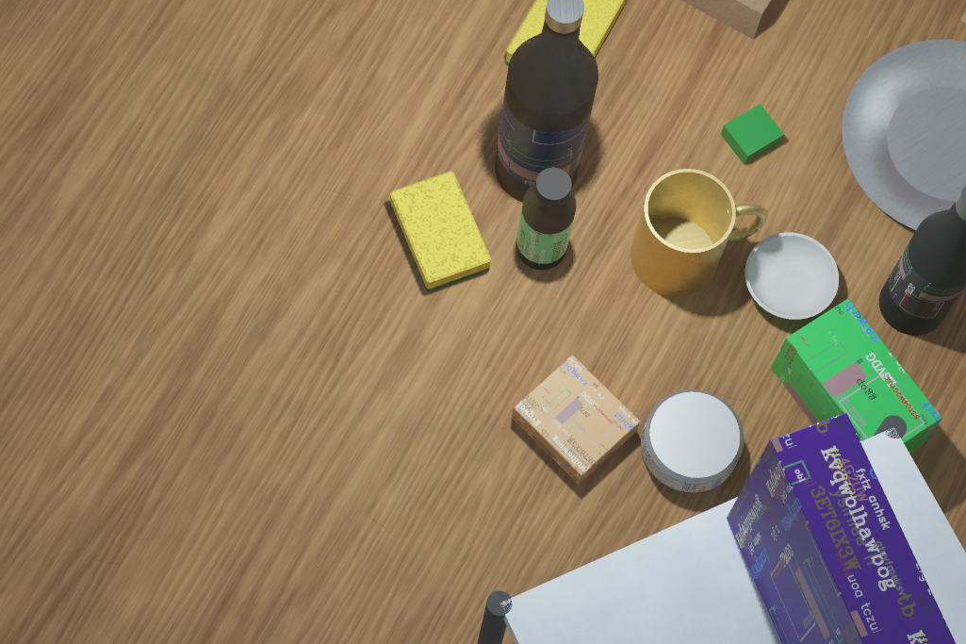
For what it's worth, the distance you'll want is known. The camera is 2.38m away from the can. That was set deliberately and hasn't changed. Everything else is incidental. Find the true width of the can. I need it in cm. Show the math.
Distance = 238.0 cm (your figure)
Edge pixels: (645, 422), (738, 459)
Span in pixels = sqrt((738 - 645)**2 + (459 - 422)**2) = 100 px
Focal length ~ 2250 px
Actual span = distance * span in pixels / focal length = 238.0 * 100 / 2250 = 10.6 cm
